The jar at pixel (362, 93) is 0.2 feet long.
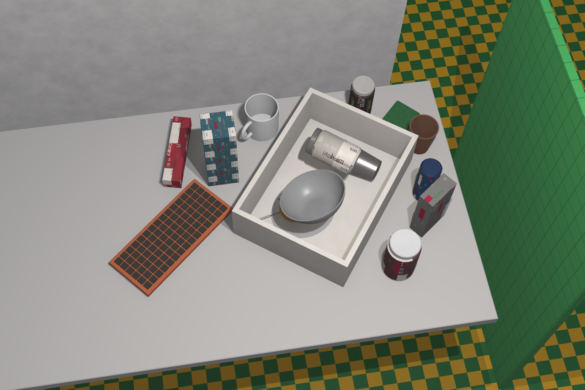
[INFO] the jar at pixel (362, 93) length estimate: 0.2 feet
